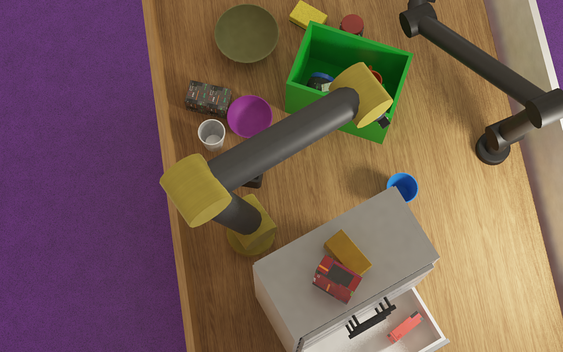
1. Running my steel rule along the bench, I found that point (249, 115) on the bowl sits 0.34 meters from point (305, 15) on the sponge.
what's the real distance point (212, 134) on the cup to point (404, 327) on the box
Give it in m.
0.76 meters
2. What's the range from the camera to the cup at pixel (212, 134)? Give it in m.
That's 2.46 meters.
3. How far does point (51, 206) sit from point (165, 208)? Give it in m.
I get 0.43 meters.
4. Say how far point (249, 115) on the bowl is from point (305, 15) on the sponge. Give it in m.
0.34 meters
